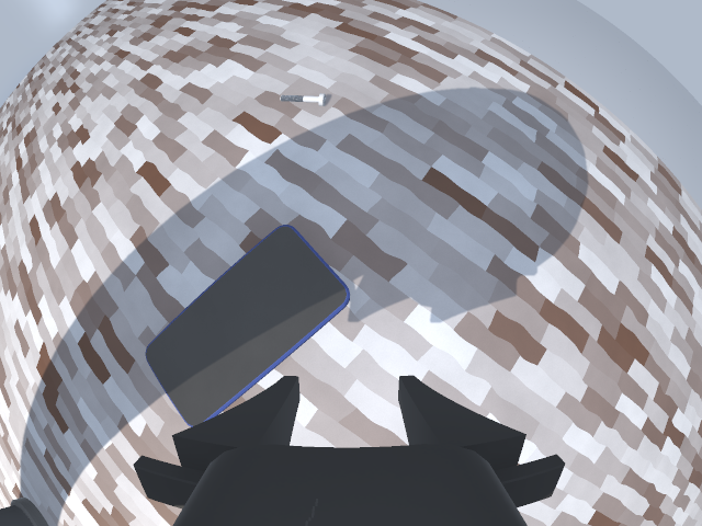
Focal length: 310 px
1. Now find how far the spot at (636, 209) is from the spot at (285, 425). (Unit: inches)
Close to 13.5 inches.
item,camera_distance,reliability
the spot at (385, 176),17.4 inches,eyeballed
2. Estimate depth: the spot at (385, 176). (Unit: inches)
Its depth is about 8.7 inches.
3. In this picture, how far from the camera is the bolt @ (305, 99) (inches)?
Depth: 9.3 inches.
